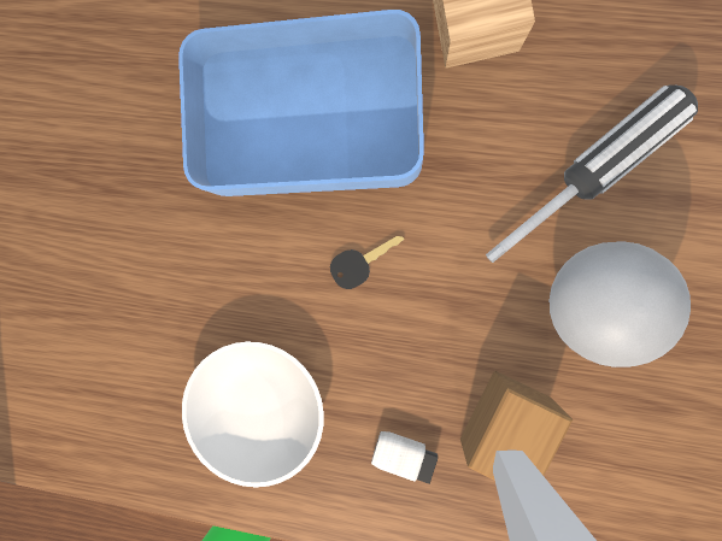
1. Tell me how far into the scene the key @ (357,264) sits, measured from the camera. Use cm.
Around 36.9 centimeters.
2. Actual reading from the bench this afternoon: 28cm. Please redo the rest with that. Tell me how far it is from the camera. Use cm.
28 centimeters.
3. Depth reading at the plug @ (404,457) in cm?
Around 27.1 centimeters.
